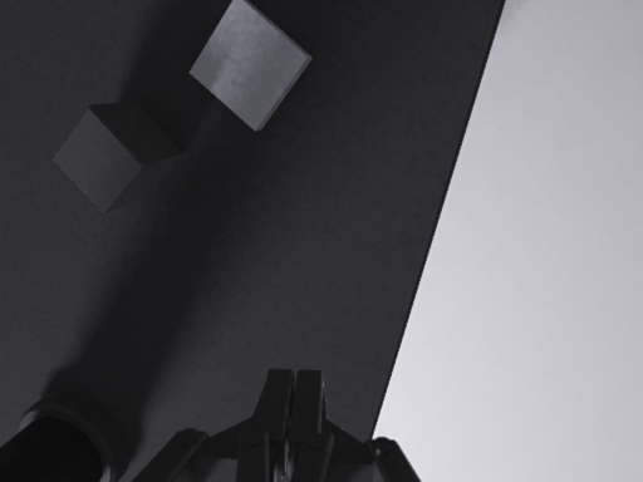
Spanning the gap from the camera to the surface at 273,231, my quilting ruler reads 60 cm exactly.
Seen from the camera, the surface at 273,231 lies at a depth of 60 cm.
